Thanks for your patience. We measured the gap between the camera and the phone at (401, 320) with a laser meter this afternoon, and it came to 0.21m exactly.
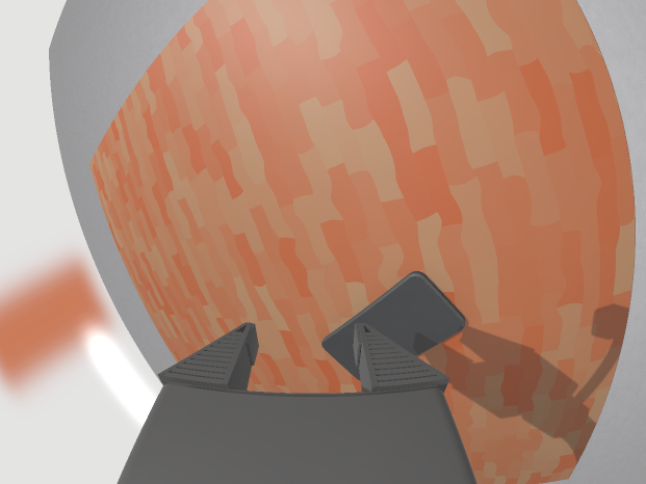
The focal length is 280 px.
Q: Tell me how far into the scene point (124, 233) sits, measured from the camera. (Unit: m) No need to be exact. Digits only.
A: 0.39
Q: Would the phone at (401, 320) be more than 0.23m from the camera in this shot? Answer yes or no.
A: no
